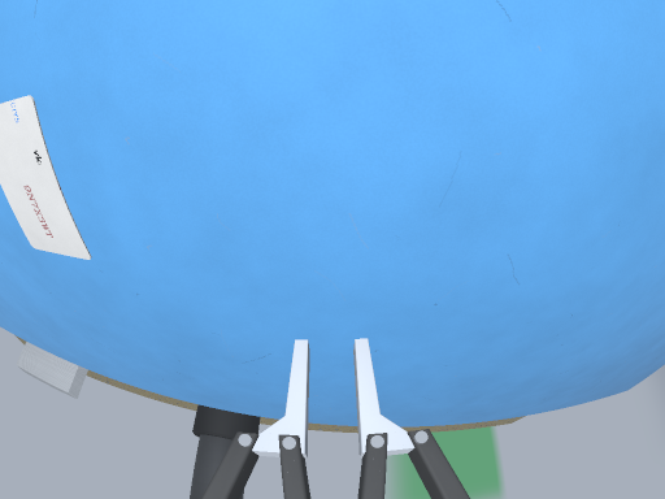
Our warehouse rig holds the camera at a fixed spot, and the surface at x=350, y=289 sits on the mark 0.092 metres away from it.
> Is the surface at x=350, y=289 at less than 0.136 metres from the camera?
Yes
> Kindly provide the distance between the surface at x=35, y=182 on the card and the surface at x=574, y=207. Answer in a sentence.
I get 0.165 metres.
